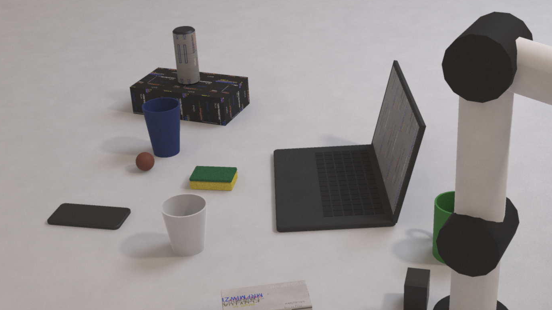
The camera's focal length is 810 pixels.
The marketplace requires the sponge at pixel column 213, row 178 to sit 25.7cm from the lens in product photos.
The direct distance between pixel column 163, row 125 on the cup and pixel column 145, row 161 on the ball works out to 8.9cm.
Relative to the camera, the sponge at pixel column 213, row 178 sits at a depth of 162.6cm.
